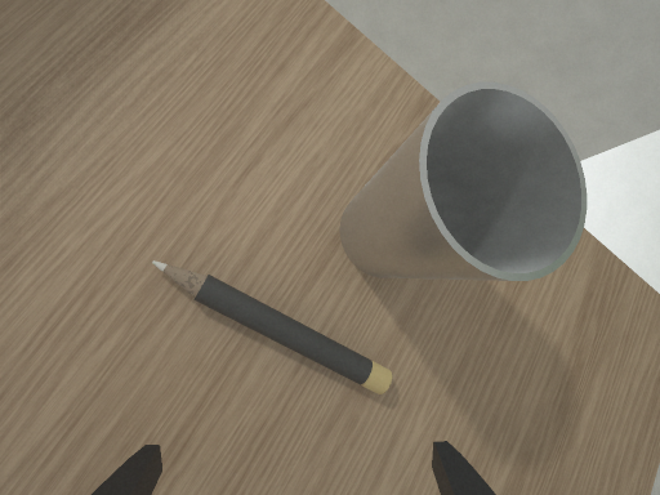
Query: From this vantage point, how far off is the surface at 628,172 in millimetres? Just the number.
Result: 1749
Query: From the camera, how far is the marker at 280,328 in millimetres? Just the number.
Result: 228
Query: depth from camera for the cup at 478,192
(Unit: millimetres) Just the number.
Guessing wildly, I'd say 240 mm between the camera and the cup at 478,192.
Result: 230
